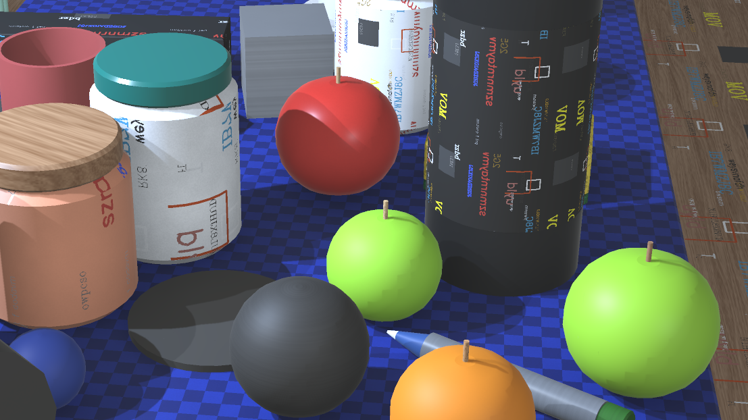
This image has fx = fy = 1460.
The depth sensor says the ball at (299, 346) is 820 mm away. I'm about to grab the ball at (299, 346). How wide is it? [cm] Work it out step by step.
Distance = 82.0 cm (your figure)
Edges: (229, 346), (369, 346)
Size in the image = 369 − 229 = 140 px
True size = distance × size in the image / focal length = 82.0 × 140 / 1460 = 7.9 cm
